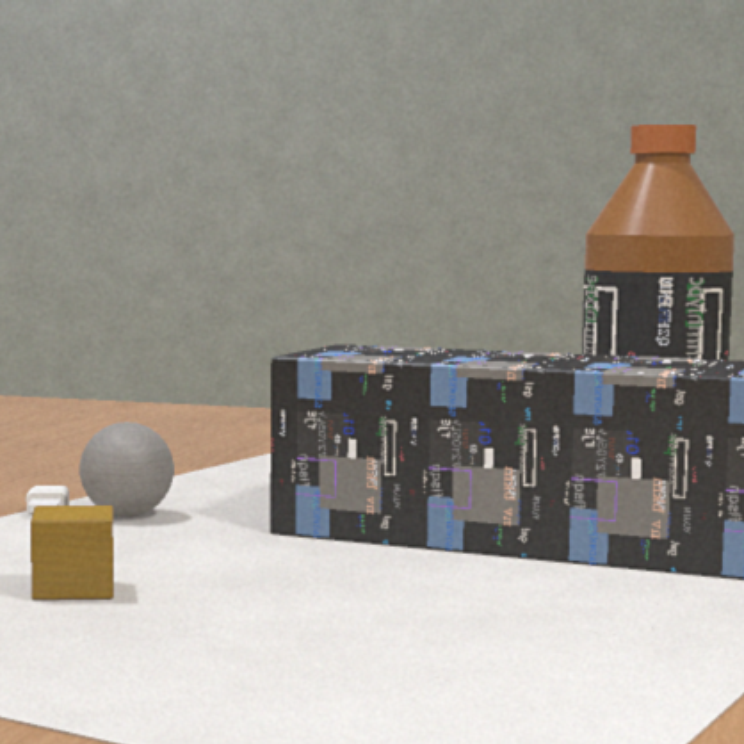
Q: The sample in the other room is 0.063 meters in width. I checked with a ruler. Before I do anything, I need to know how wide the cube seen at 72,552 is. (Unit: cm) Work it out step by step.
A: Distance ≈ 53.4 cm
Edges: (31, 552), (113, 552)
Apparent size = 113 − 31 = 82 px
Focal length ≈ 1620 px
Real size = distance × apparent size / focal length = 53.4 × 82 / 1620 = 2.7 cm
